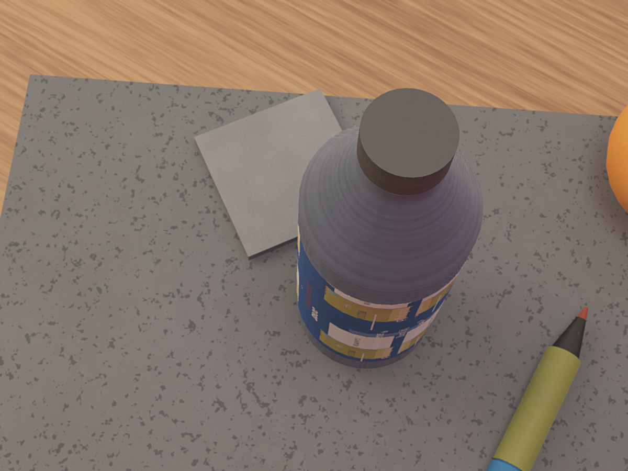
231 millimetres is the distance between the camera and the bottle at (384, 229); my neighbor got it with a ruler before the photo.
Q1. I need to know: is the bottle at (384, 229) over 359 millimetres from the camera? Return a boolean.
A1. False

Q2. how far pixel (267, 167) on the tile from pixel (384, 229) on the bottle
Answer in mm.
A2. 135 millimetres

